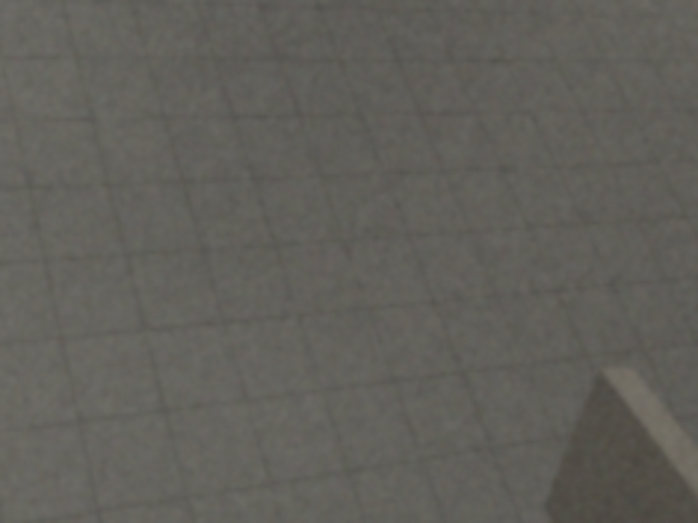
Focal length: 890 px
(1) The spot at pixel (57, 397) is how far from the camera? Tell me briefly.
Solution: The spot at pixel (57, 397) sits 5.5 inches from the camera.
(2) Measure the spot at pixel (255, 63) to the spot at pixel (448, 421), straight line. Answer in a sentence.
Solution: Measured point to point, the spot at pixel (255, 63) and the spot at pixel (448, 421) are 3.4 inches apart.
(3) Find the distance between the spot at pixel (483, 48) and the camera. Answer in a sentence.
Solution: The spot at pixel (483, 48) has a depth from the camera of 9.3 inches.
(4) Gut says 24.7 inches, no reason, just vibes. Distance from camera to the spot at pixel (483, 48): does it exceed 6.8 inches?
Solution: Yes
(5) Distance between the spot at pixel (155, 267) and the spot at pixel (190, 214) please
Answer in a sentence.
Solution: The direct distance between the spot at pixel (155, 267) and the spot at pixel (190, 214) works out to 0.6 inches.
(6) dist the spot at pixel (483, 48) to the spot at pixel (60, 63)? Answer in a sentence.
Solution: Measured in 3D, the distance from the spot at pixel (483, 48) to the spot at pixel (60, 63) is 4.2 inches.
